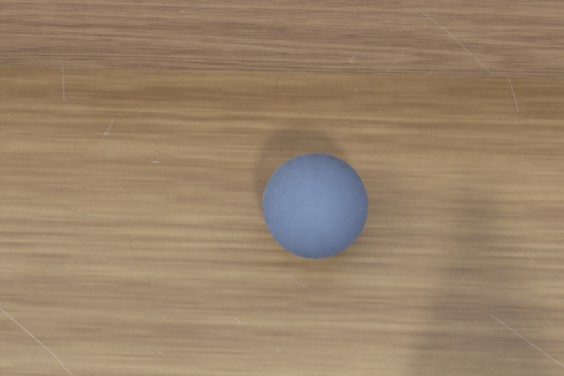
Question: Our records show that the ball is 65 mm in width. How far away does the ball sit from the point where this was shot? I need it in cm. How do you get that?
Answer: Real size = 6.5 cm (as stated)
Edge pixels: (262, 205), (368, 205)
Size in pixels = 368 - 262 = 106 px
Focal length ≈ 1000 px
Distance = focal length * real size / size in pixels = 1000 * 6.5 / 106 = 61.3 cm
